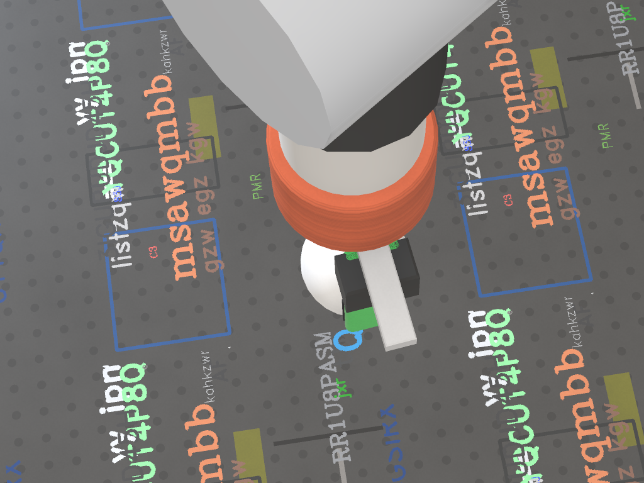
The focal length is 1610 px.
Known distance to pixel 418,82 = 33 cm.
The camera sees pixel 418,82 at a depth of 33 cm.
